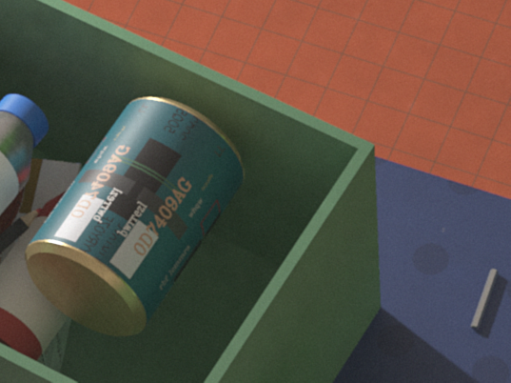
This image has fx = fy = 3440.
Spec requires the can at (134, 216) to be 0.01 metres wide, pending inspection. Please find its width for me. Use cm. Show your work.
Distance ≈ 179.8 cm
Edges: (78, 176), (192, 255)
Apparent size = √((192 - 78)² + (255 - 176)²) = 139 px
Actual size = distance × apparent size / focal length = 179.8 × 139 / 3440 = 7.3 cm
